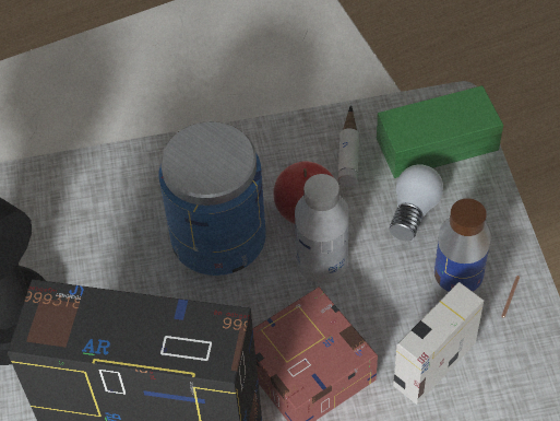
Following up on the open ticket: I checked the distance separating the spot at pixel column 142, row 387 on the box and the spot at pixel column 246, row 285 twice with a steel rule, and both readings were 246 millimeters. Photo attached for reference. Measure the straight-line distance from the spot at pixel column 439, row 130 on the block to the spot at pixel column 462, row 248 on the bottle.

about 149 millimeters

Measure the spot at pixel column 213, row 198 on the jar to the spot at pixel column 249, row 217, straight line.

about 48 millimeters

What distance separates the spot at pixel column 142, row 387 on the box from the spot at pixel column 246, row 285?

246 millimeters

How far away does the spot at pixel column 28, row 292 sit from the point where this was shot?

about 789 millimeters

